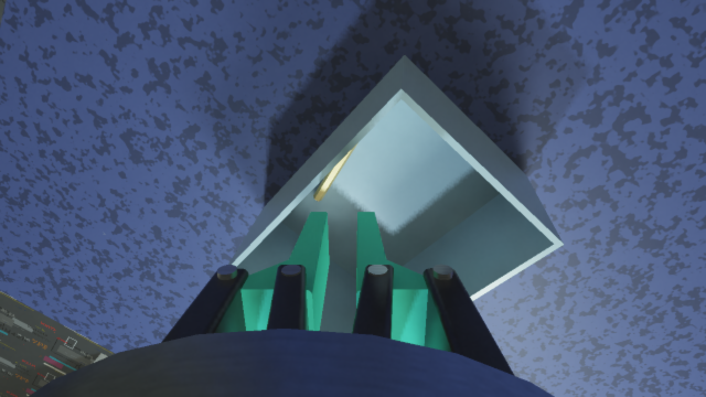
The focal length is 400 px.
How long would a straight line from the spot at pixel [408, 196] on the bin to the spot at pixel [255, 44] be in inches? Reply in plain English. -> Between the spot at pixel [408, 196] on the bin and the spot at pixel [255, 44], the distance is 3.8 inches.
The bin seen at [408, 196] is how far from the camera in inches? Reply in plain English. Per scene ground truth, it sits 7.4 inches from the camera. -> The camera sees the bin seen at [408, 196] at a depth of 7.4 inches.
